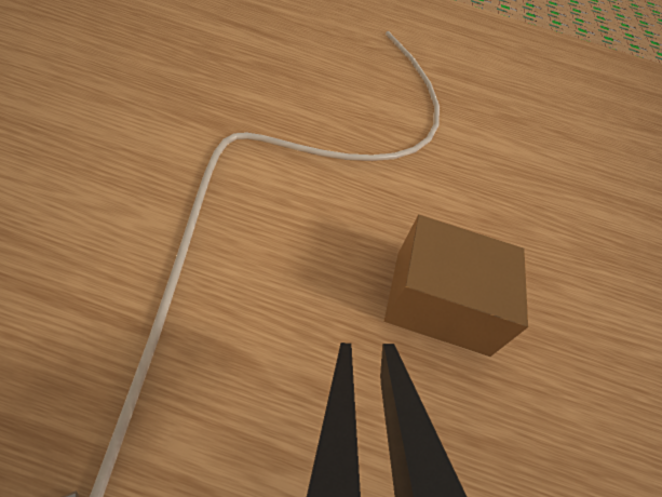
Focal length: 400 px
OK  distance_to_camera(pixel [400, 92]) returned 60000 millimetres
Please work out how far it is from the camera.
It looks closer to 299 millimetres, so I'd double-check that 60000 millimetres.
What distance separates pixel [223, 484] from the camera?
approx. 132 millimetres
